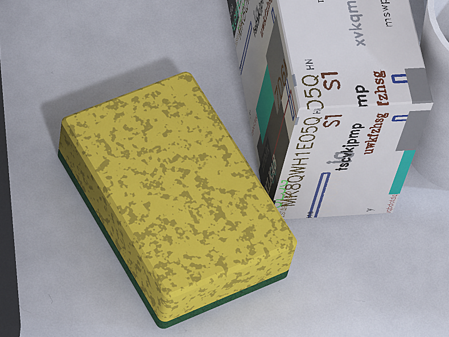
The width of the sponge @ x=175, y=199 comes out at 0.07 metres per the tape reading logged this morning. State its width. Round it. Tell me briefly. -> 0.07 metres
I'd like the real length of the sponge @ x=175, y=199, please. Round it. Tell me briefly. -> 0.1 metres end to end.
